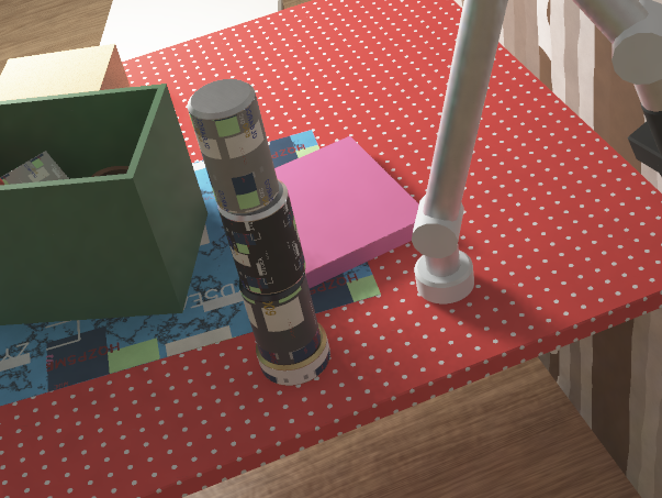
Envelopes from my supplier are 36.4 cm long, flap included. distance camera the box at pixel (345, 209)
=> 134.8 cm
